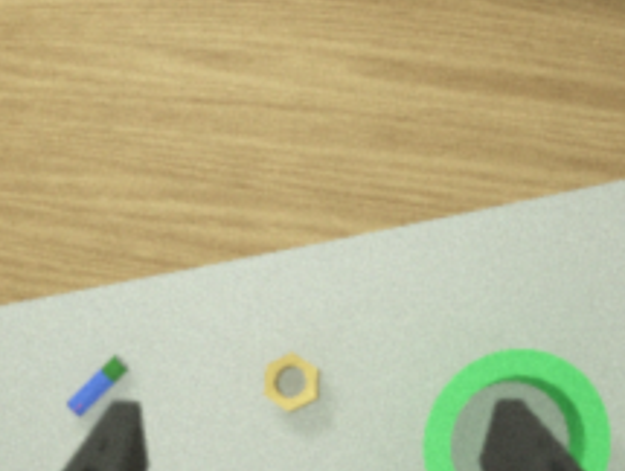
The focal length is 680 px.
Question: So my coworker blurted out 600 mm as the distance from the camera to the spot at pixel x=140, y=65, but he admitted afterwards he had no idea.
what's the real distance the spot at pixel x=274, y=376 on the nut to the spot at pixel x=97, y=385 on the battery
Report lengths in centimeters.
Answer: 12.3

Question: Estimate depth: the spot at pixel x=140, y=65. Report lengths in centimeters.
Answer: 52

